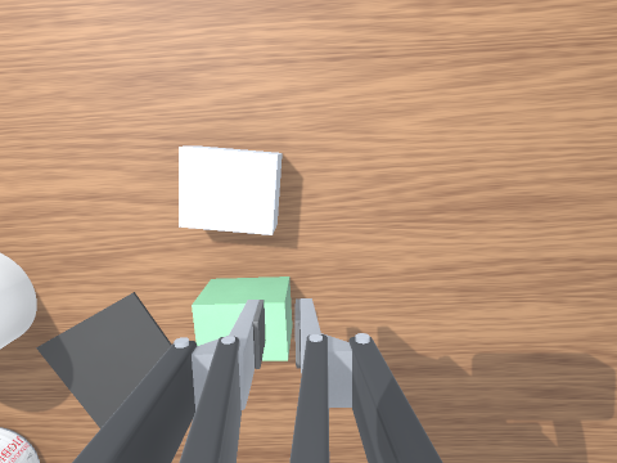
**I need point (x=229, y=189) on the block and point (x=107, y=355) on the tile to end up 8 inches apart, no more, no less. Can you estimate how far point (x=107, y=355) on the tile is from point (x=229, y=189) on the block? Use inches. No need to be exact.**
Roughly 7 inches.

